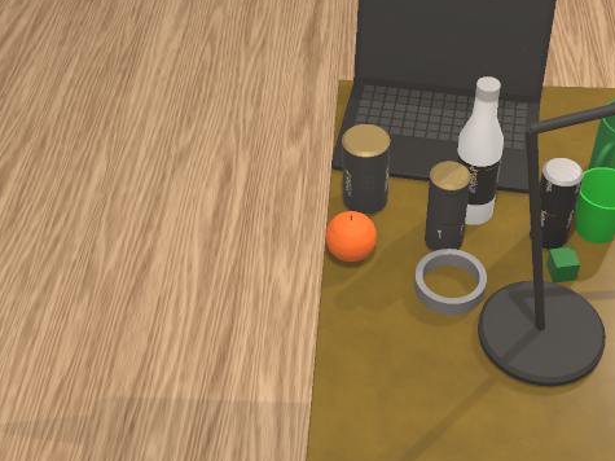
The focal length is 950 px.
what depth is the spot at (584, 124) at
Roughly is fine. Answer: Seen from the camera, the spot at (584, 124) lies at a depth of 149 cm.
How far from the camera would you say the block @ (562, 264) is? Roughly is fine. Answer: The depth at the block @ (562, 264) is 125 cm.
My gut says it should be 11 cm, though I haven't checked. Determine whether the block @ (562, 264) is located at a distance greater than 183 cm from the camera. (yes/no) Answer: No.
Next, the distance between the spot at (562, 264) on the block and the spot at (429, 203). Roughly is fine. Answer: The spot at (562, 264) on the block and the spot at (429, 203) are 19 cm apart.
